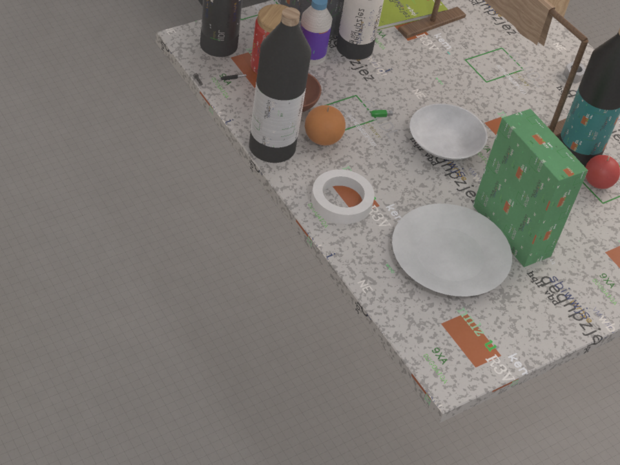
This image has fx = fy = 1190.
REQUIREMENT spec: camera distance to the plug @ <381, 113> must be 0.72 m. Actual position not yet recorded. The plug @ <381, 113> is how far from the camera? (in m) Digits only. 2.29
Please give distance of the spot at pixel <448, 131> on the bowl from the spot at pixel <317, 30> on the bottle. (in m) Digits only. 0.32
